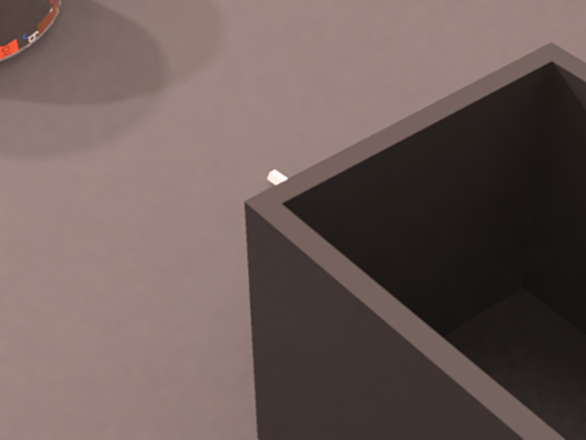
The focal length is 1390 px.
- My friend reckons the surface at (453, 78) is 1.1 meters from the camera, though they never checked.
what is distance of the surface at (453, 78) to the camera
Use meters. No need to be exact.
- 0.47 meters
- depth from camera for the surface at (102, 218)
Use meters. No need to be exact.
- 0.42 meters
